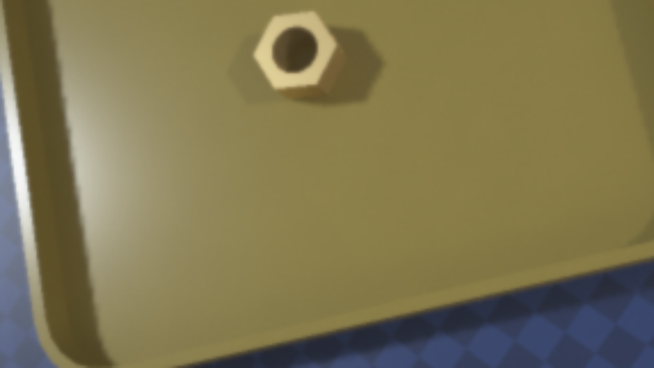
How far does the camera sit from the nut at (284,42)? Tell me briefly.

Its depth is about 38.8 centimetres.

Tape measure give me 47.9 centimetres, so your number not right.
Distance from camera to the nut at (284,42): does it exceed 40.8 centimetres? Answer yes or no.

yes

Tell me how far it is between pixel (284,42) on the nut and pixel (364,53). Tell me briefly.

4.4 centimetres

